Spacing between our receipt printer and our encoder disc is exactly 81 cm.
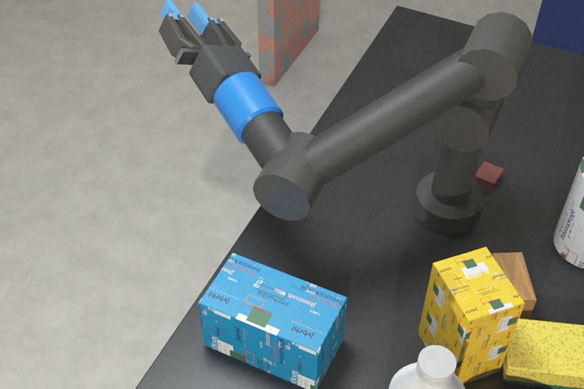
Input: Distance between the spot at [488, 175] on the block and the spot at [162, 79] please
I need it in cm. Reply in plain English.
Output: The Euclidean distance from the spot at [488, 175] on the block to the spot at [162, 79] measures 137 cm.
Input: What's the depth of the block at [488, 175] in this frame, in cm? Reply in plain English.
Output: The range from the camera to the block at [488, 175] is 102 cm.
